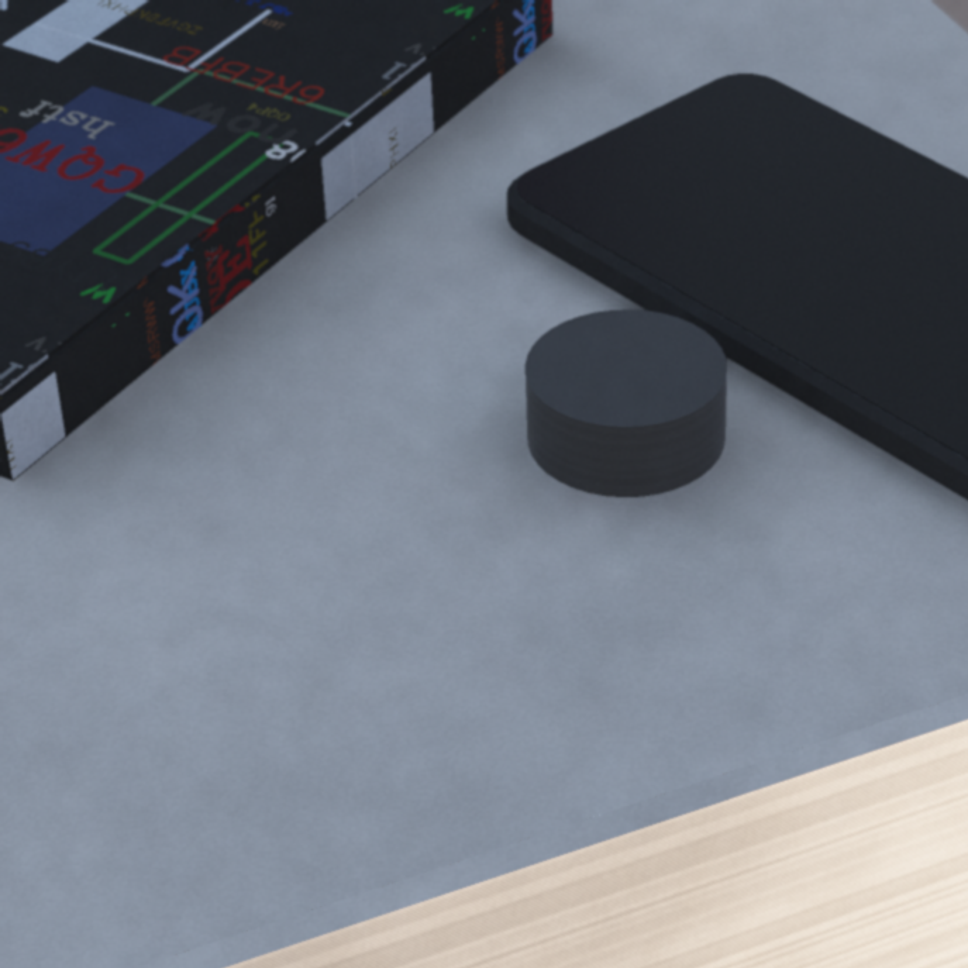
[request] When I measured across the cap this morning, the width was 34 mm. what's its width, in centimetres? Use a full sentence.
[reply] The physical width of the cap comes out to 3.4 cm.
